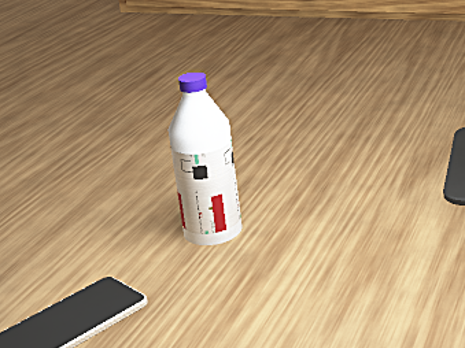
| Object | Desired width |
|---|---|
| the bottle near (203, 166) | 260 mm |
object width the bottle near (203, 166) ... 67 mm
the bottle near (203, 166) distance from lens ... 1029 mm
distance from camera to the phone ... 918 mm
